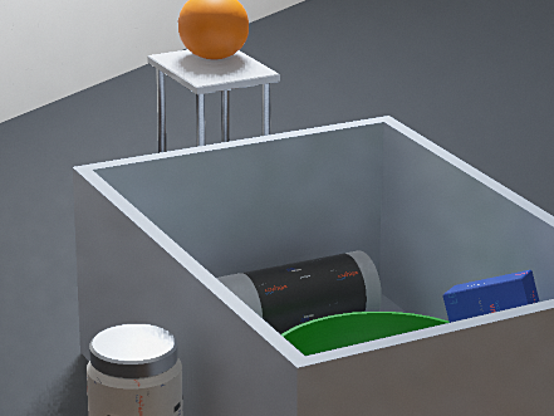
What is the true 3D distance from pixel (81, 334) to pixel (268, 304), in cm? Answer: 16
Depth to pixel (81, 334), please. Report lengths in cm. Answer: 158
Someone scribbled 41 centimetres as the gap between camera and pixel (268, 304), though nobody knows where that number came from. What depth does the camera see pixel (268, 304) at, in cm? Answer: 155
